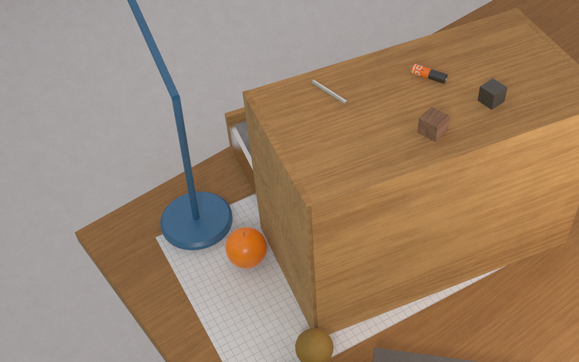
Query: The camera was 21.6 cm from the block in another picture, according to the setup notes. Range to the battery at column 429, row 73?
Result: about 105.1 cm
